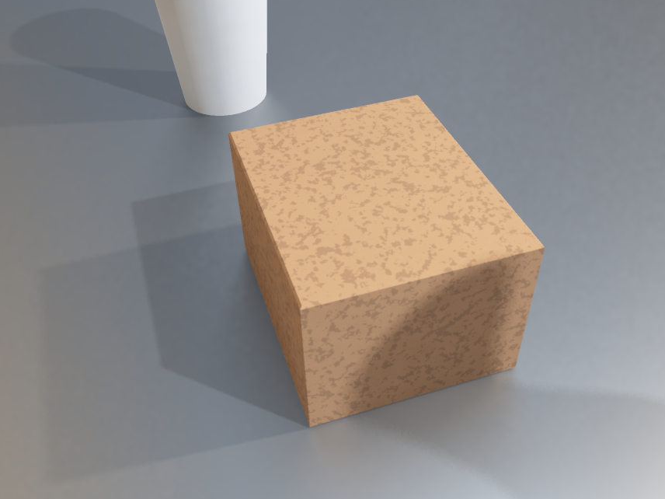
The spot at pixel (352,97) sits 40.6 centimetres from the camera.
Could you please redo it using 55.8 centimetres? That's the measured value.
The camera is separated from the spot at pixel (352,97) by 55.8 centimetres.
